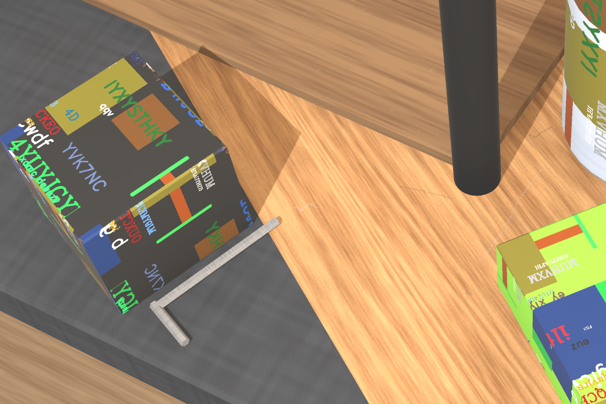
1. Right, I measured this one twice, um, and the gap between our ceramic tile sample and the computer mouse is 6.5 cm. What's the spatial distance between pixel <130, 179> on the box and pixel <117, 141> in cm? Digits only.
1.9
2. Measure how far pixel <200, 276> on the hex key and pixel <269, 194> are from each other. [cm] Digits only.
4.6
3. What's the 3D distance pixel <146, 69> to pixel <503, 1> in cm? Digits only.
15.8
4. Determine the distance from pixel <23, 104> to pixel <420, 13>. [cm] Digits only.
17.8
